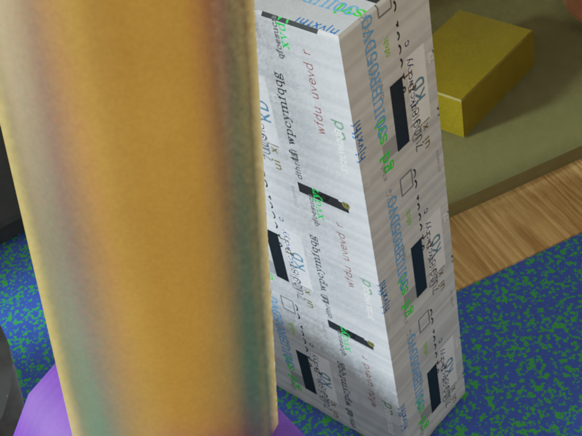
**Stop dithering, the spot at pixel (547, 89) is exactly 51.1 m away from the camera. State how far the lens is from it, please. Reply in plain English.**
51.1 m can't be right. It looks like about 51.1 cm.

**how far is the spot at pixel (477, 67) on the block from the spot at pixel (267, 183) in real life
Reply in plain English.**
That's roughly 20.2 cm.

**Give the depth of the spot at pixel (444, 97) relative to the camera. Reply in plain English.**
Roughly 48.6 cm from the viewpoint.

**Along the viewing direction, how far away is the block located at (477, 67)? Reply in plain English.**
The depth is 49.6 cm.

